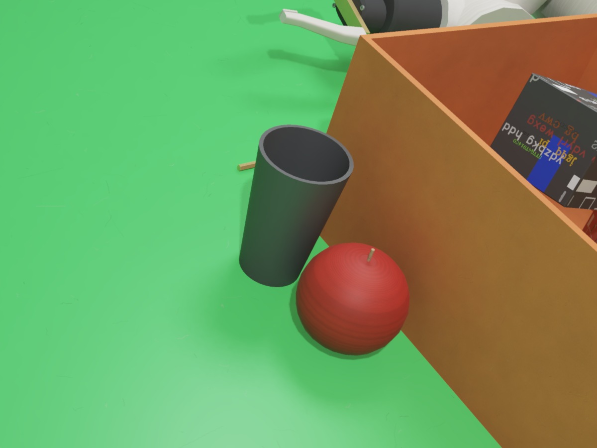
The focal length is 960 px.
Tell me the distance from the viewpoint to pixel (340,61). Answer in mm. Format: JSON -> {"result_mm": 1025}
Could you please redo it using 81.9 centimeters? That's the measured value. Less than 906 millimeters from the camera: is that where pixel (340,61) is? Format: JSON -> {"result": true}
